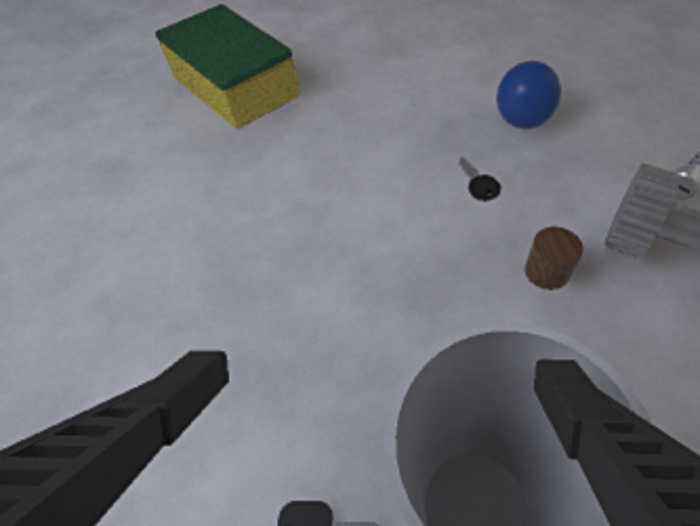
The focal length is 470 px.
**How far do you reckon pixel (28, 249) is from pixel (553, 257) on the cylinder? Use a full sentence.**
The vector from pixel (553, 257) on the cylinder to pixel (28, 249) has a length of 30.4 centimetres.

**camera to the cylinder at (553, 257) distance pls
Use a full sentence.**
The cylinder at (553, 257) has a depth from the camera of 23.7 centimetres.

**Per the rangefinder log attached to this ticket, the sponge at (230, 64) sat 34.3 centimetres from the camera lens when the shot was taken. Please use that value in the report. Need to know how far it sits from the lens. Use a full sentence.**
The sponge at (230, 64) sits 34.3 centimetres from the camera.

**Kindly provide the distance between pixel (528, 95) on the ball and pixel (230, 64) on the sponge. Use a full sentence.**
A string stretched from pixel (528, 95) on the ball to pixel (230, 64) on the sponge would measure 20 centimetres.

